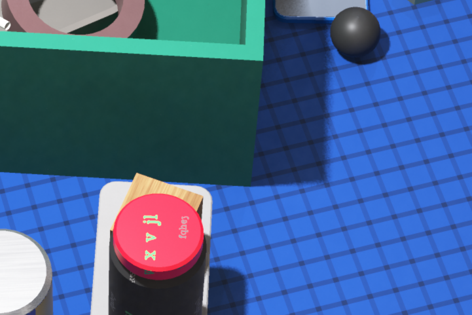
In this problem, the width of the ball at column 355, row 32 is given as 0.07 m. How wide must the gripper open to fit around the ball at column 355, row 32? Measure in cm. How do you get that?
Real size = 7.0 cm (as stated)
Answer: 7.0 cm
